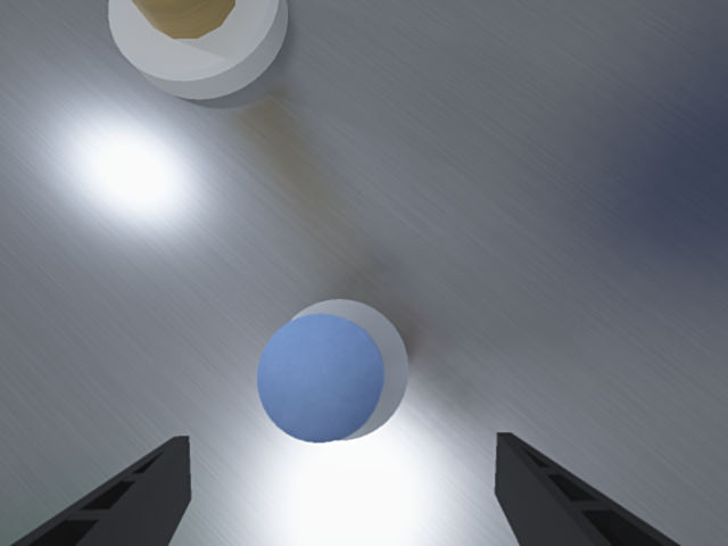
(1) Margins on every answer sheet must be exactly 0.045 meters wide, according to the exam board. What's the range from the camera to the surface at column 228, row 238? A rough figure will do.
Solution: 0.23 meters
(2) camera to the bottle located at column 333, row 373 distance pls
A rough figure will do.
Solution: 0.11 meters
